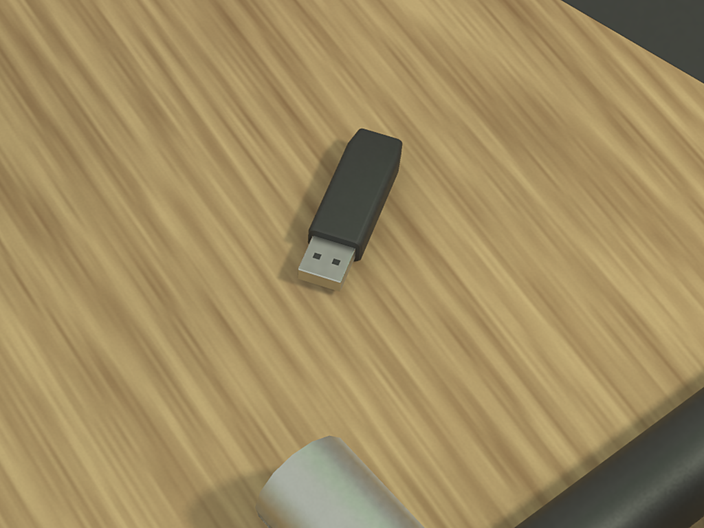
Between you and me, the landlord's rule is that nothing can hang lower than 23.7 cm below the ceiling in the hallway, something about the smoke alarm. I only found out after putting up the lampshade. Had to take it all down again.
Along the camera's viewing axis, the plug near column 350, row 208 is 54.4 cm out.
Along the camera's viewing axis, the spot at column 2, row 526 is 49.4 cm out.
